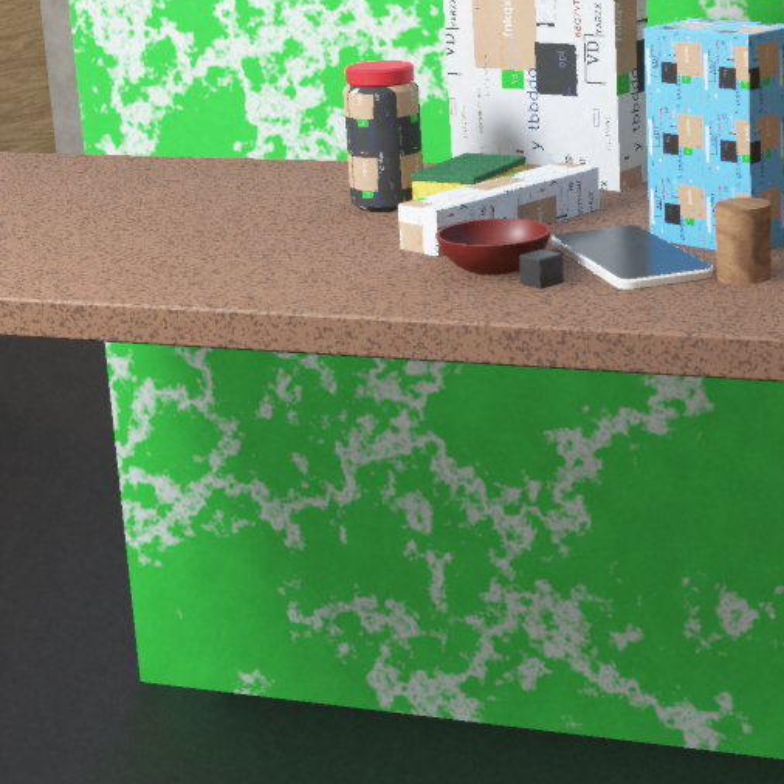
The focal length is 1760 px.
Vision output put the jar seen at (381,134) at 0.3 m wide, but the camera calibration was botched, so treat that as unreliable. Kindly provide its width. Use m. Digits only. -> 0.06
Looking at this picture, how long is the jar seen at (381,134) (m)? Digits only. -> 0.13
